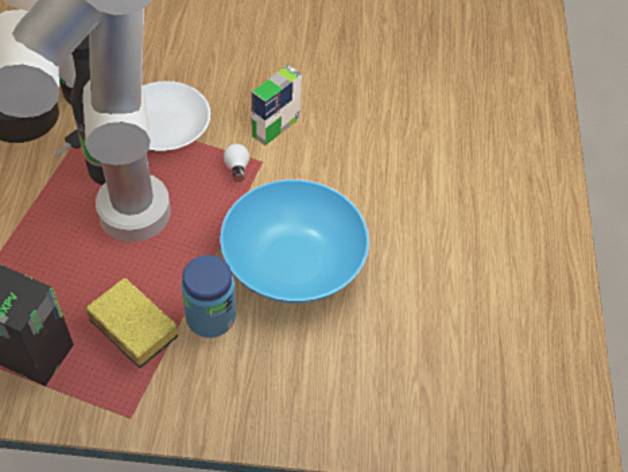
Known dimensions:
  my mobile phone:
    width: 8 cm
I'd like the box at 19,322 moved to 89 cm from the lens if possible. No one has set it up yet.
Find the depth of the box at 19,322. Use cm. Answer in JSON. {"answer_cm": 89.6}
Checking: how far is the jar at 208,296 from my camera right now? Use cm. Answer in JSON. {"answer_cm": 96.9}
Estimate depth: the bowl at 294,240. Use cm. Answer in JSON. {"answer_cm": 113.4}
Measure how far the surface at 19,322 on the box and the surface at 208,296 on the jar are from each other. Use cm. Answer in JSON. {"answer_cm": 20.5}
